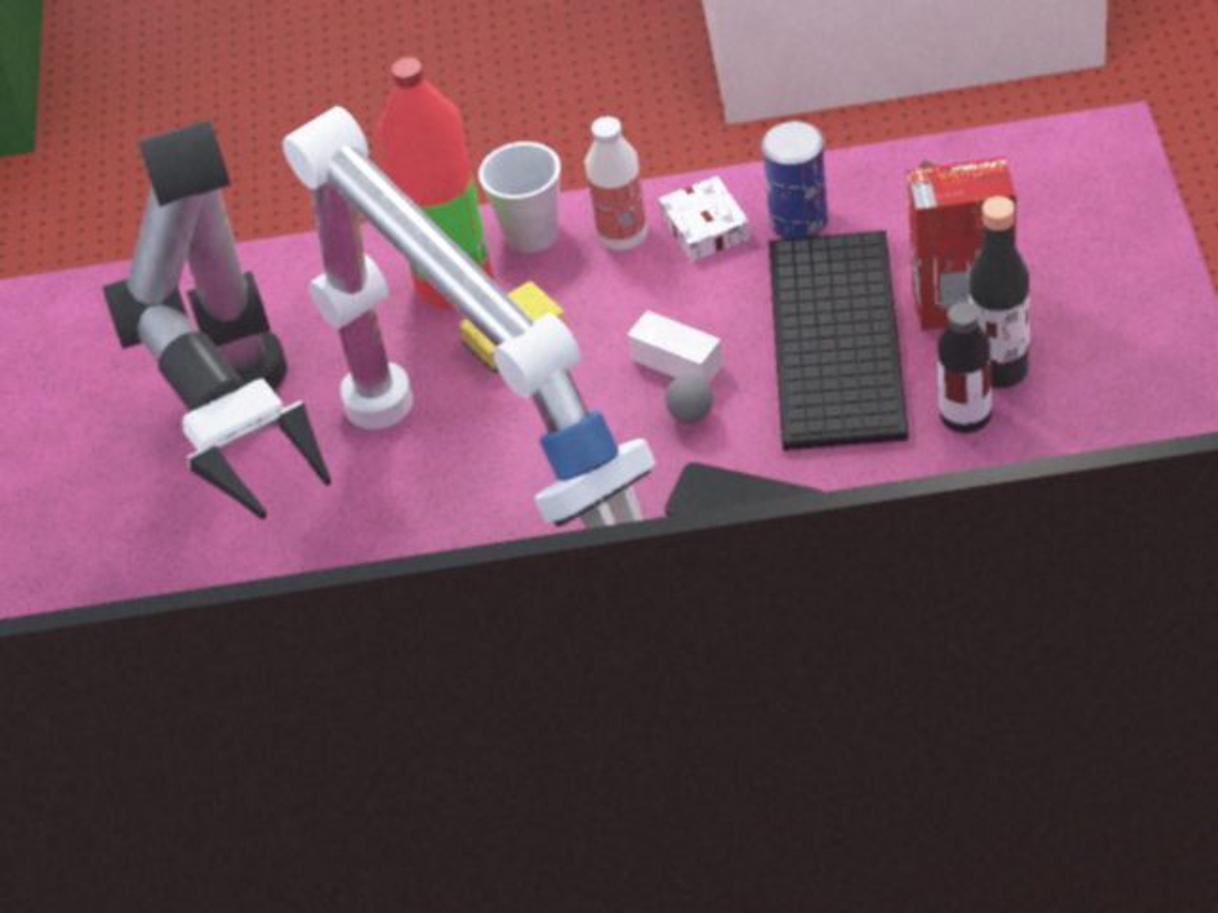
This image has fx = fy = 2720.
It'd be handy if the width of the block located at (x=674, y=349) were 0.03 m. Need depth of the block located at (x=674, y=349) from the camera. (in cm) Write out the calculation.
True span ≈ 5.4 cm
Edge pixels: (666, 373), (685, 325)
Span in the image = √((685 − 666)² + (373 − 325)²) = 52 px
Distance from the camera = focal length × true span ÷ span in the image = 2720 × 5.4 ÷ 52 = 282.5 cm
